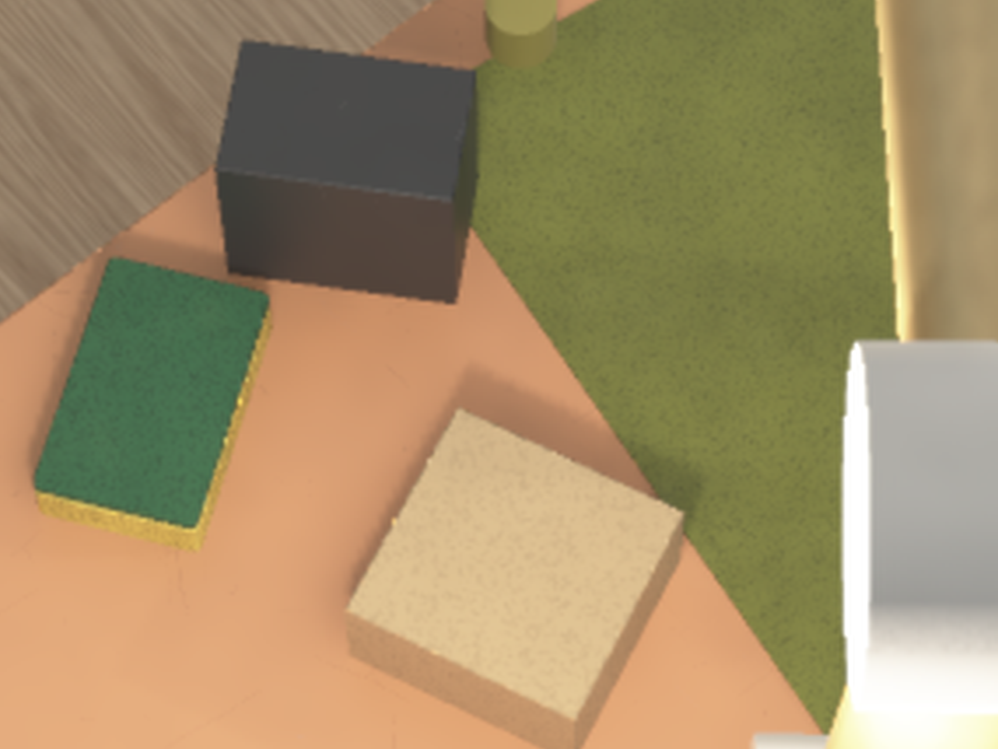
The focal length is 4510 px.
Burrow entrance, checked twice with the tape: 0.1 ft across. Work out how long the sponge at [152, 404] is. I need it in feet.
0.3 ft

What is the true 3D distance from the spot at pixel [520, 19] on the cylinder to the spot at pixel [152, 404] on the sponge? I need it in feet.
0.7 ft

